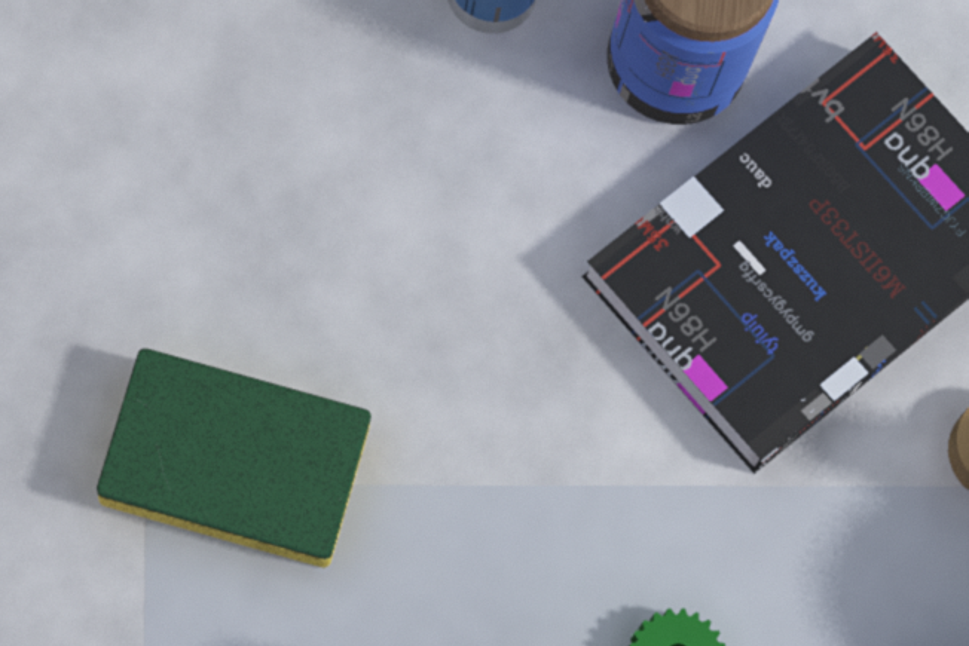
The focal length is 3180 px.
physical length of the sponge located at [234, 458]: 0.11 m
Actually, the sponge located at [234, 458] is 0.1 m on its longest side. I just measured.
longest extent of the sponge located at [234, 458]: 0.1 m
